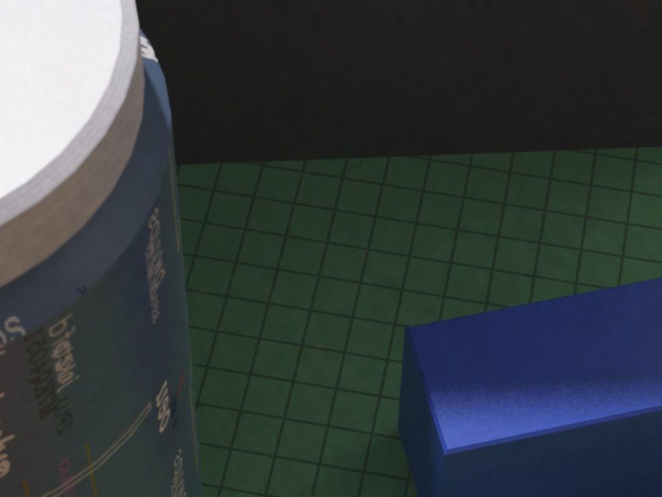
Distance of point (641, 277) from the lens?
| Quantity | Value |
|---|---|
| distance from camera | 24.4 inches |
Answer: 24.4 inches.
